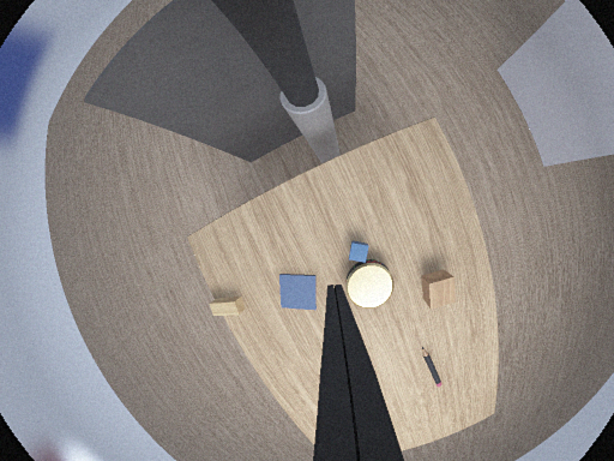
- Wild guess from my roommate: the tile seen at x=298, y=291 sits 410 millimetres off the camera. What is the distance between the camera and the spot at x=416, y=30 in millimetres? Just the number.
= 845
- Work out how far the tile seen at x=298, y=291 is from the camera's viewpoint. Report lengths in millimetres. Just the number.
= 414
